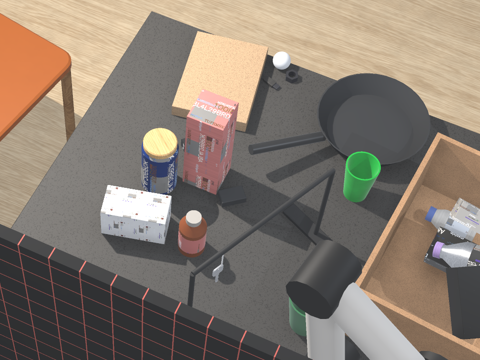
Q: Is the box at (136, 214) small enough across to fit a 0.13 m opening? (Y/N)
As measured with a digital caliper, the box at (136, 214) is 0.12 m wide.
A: Y
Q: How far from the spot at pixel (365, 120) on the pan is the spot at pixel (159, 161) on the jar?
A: I get 0.45 m.
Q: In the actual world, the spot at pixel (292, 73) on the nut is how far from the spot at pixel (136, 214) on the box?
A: It comes to 0.48 m.
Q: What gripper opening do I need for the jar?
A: 0.06 m wide.
